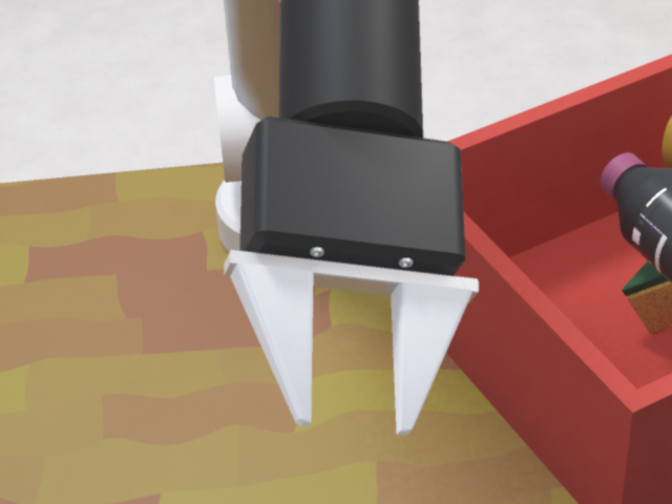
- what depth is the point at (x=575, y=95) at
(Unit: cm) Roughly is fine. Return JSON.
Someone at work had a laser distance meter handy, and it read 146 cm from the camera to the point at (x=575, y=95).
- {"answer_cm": 146}
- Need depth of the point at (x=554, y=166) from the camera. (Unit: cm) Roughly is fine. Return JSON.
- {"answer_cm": 148}
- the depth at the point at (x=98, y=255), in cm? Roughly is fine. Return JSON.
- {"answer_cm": 156}
